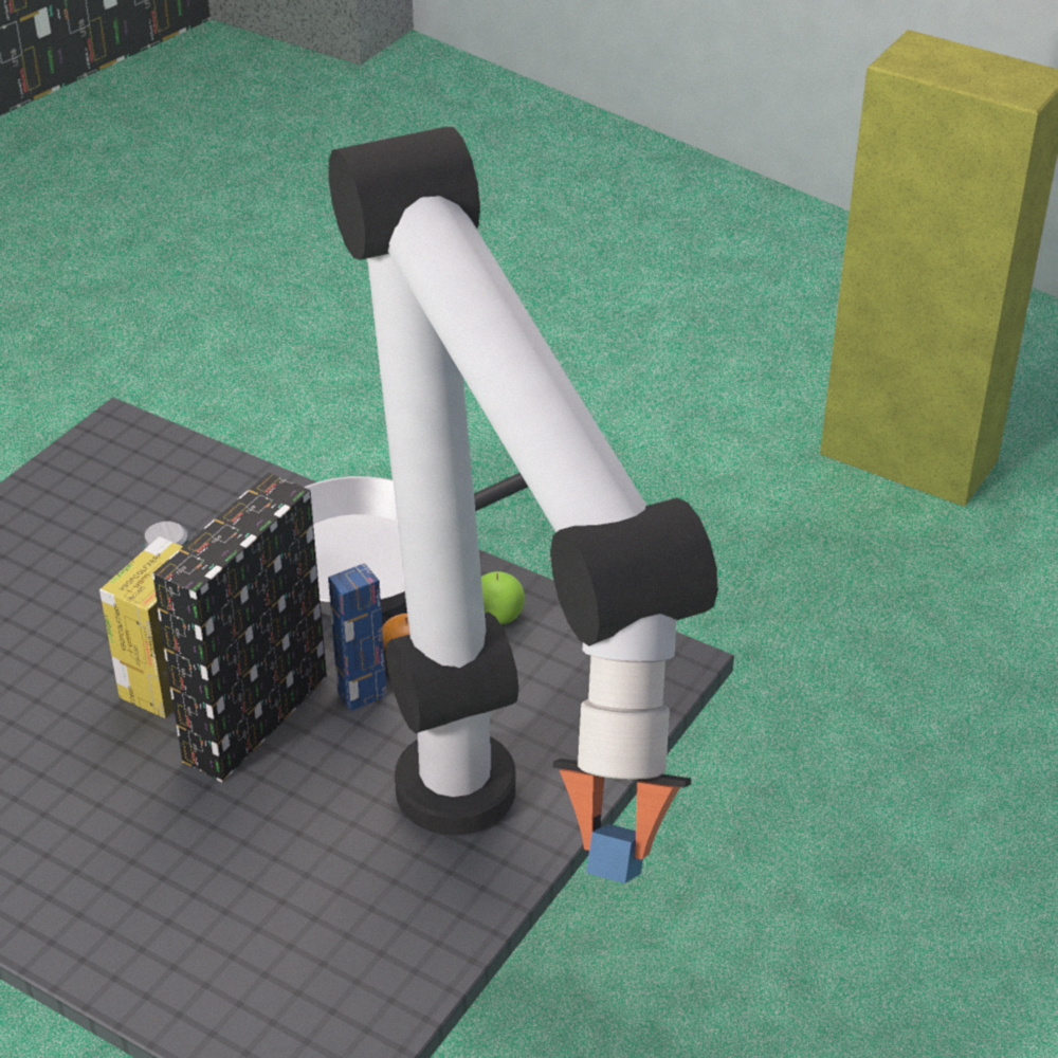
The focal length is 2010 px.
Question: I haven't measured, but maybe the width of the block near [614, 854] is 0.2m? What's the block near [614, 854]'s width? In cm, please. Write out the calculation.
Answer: Depth ≈ 170.6 cm
Endpoints: (589, 849), (634, 856)
Apparent size = sqrt((634 - 589)^2 + (856 - 849)^2) = 46 px
True size = depth * apparent size / focal length = 170.6 * 46 / 2010 = 3.9 cm
